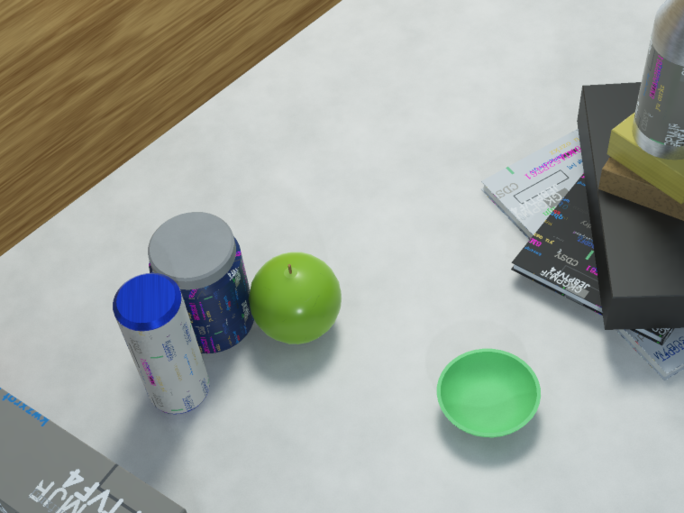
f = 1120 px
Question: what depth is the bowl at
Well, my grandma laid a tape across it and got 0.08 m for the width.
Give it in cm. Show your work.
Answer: Real span = 8.0 cm (your figure)
Opposite edges: (437, 393), (540, 393)
Span in pixels = 540 − 437 = 103 px
Depth = focal length × real span / span in pixels = 1120 × 8.0 / 103 = 87.0 cm
